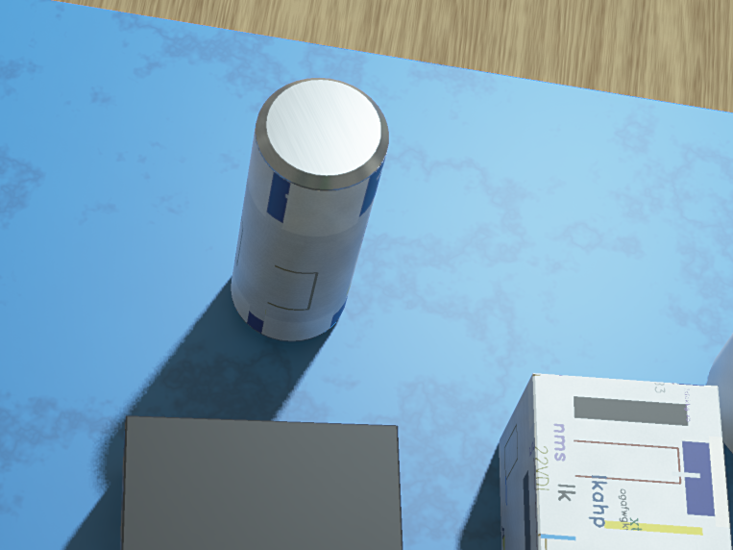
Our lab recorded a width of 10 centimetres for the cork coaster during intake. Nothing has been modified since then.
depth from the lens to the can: 72 centimetres.
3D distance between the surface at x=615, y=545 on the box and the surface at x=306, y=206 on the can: 18 centimetres.
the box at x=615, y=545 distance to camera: 71 centimetres.
